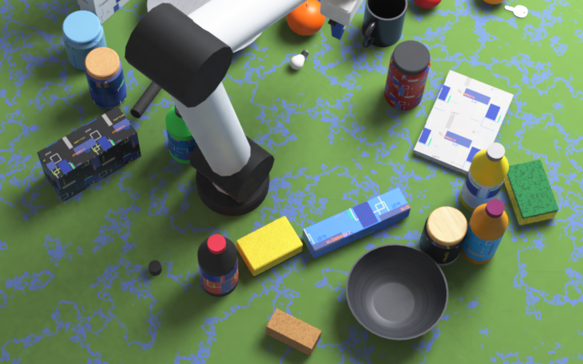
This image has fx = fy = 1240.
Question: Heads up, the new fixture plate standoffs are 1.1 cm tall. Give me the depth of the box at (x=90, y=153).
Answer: 218 cm

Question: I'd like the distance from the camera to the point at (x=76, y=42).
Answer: 227 cm

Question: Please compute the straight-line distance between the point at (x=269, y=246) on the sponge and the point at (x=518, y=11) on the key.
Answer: 71 cm

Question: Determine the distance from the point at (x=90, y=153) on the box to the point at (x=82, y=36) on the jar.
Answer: 24 cm

